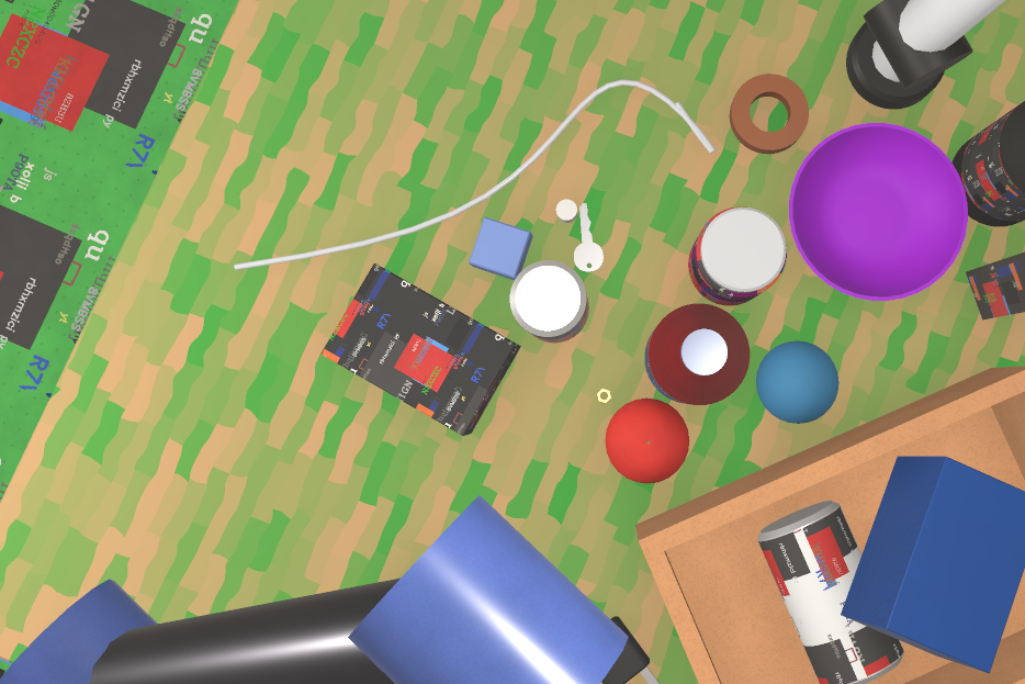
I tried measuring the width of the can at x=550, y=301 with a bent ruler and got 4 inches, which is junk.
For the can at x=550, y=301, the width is 2 inches.
